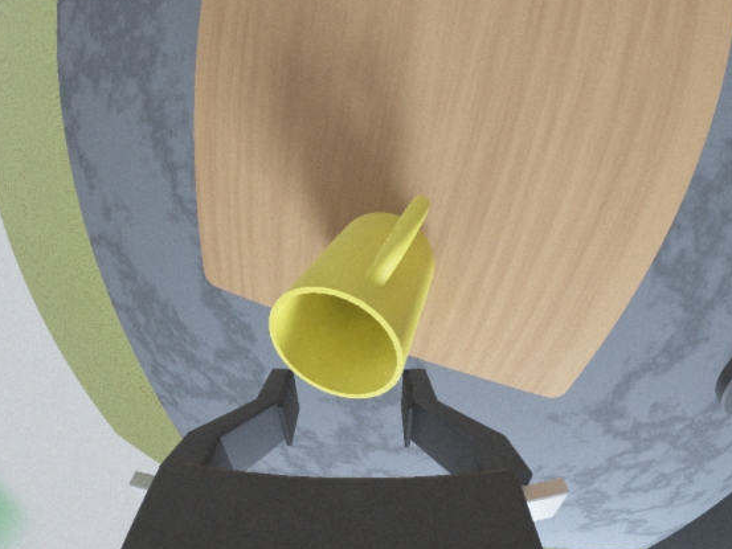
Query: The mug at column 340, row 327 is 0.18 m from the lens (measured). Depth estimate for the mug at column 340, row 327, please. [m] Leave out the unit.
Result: 0.18
